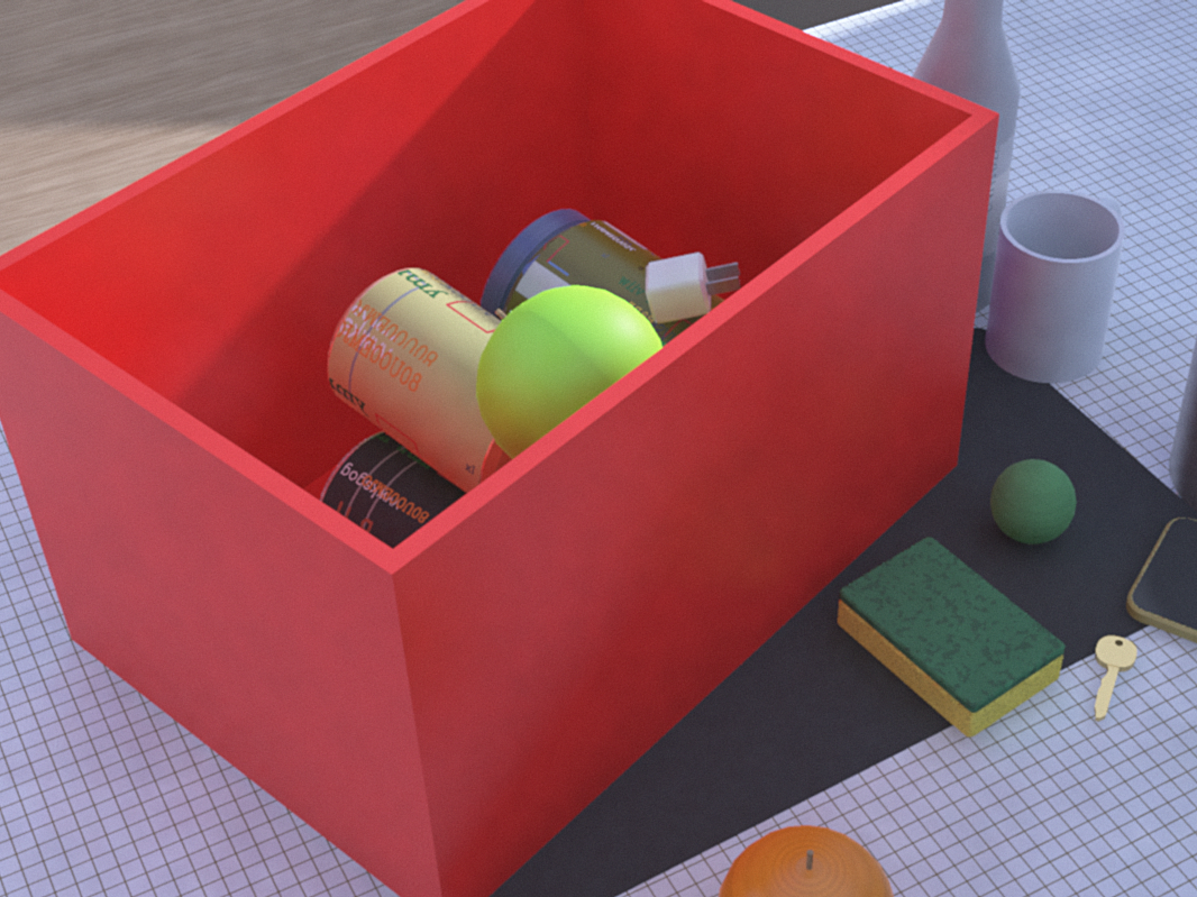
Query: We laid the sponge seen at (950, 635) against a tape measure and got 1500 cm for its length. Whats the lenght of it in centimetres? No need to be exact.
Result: About 10 cm, going by the photo. Is 1500 cm a typo?
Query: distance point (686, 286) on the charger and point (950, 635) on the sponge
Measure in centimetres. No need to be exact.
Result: 21 cm
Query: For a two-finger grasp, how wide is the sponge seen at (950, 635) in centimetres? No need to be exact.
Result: 6 cm
